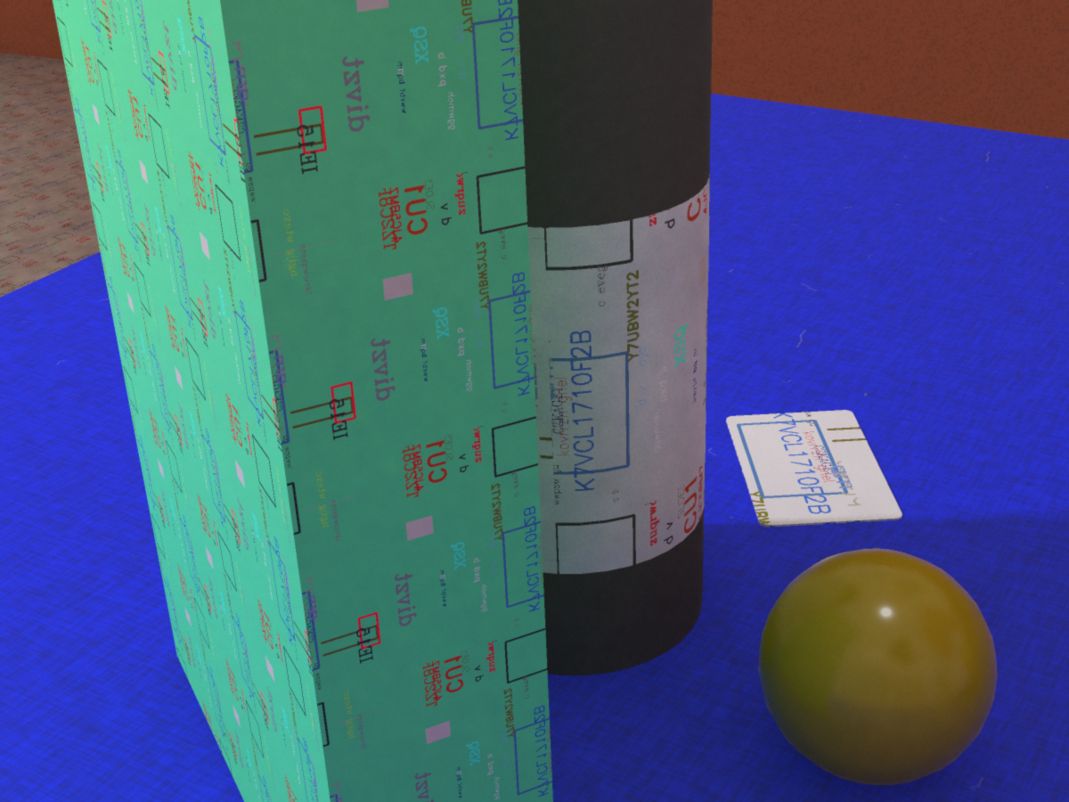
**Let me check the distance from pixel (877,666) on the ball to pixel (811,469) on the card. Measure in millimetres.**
199 mm.

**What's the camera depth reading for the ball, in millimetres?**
392 mm.

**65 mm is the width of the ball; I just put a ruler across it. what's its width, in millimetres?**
65 mm.

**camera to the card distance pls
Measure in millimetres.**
590 mm.

